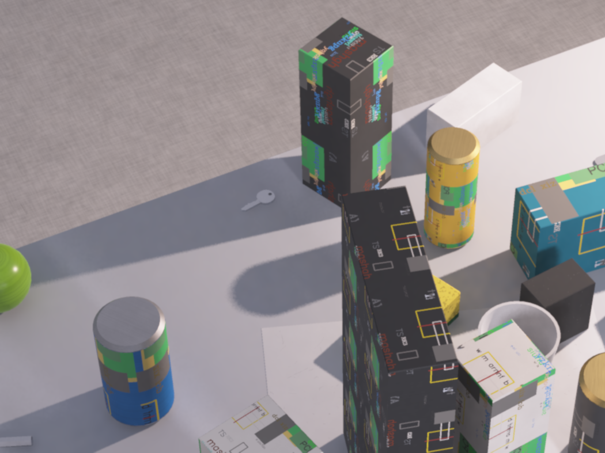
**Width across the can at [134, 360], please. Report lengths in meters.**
around 0.06 meters

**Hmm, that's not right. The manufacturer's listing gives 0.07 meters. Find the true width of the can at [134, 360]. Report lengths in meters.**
0.07 meters

